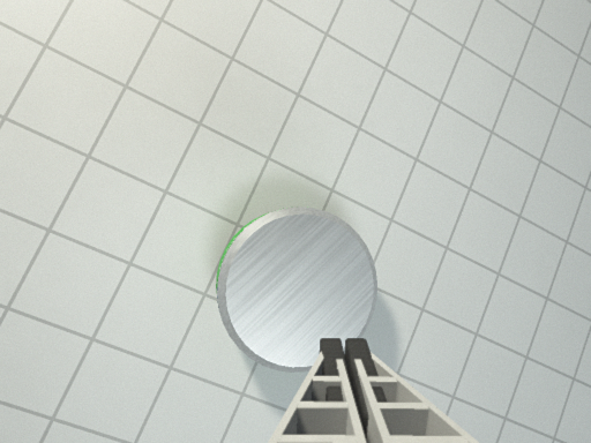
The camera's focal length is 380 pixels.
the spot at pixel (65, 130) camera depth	7.9 inches.
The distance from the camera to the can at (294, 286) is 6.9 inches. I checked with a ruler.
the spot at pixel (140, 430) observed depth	7.4 inches.
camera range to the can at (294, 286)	6.9 inches.
